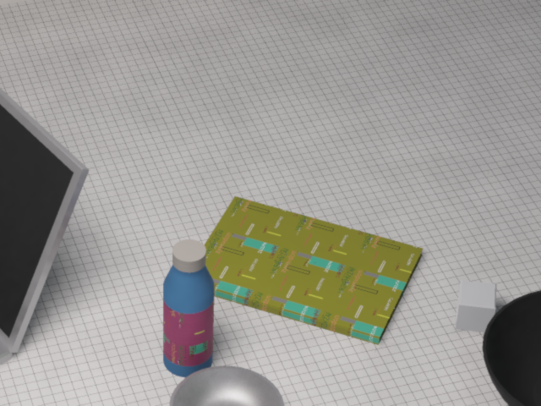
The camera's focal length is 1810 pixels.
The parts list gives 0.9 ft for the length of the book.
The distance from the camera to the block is 7.6 ft.
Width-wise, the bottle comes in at 0.2 ft.
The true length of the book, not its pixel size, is 0.9 ft.
